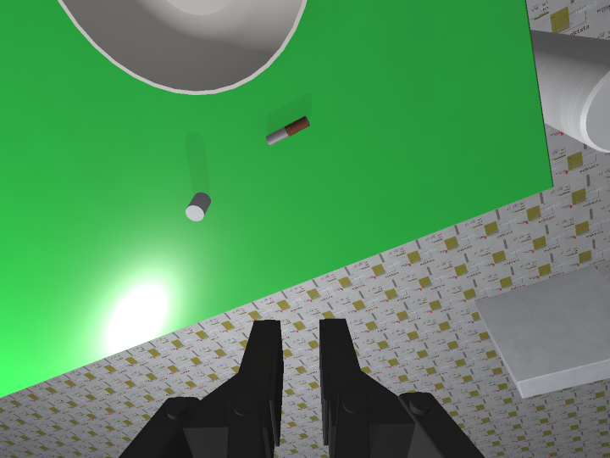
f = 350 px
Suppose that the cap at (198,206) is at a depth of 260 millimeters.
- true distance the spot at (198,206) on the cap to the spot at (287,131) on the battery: 87 millimeters
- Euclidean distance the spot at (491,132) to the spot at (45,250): 383 millimeters
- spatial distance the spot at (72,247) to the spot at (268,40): 251 millimeters
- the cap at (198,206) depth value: 260 millimeters
